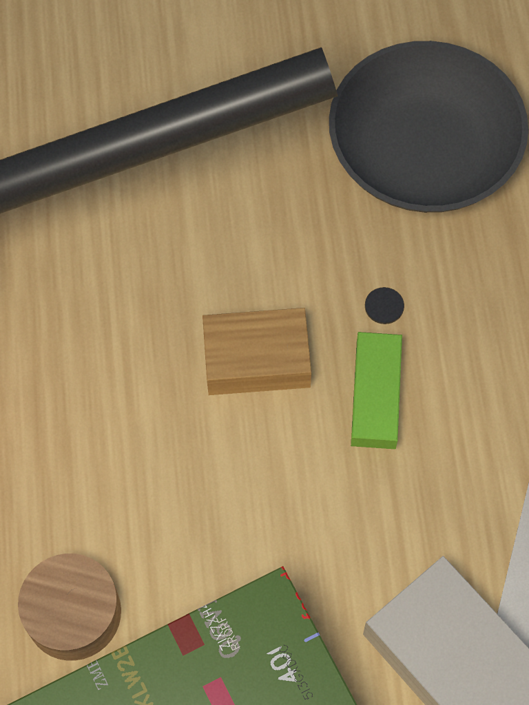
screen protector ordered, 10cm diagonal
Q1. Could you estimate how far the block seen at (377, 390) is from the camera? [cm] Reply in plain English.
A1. The z-distance from the camera to the block seen at (377, 390) is 68.1cm.

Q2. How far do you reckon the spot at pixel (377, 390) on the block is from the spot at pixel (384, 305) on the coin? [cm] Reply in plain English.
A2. Between the spot at pixel (377, 390) on the block and the spot at pixel (384, 305) on the coin, the distance is 5cm.

